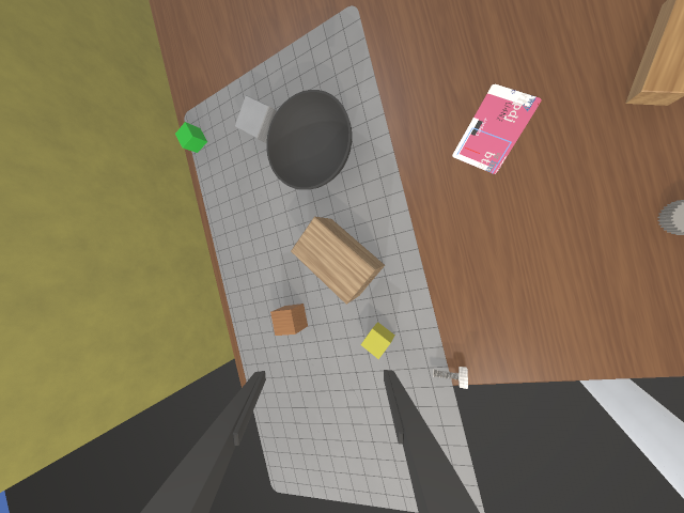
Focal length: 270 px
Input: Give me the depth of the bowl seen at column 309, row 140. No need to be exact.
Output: ~39 cm
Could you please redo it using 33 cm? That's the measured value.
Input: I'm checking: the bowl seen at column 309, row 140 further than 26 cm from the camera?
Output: Yes
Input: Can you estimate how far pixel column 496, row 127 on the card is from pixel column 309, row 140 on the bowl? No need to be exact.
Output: ~20 cm
